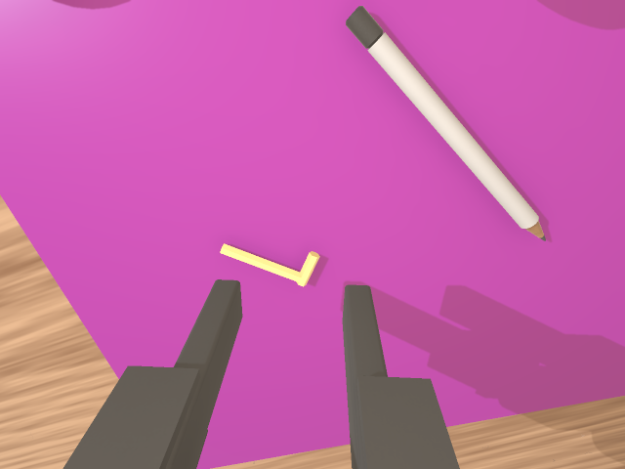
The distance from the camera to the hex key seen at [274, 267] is 20.3 centimetres.
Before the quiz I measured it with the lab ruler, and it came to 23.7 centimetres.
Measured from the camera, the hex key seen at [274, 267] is 23.7 centimetres away.
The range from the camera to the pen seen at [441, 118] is 19.4 centimetres.
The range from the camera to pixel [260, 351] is 27.2 centimetres.
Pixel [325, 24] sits 18.7 centimetres from the camera.
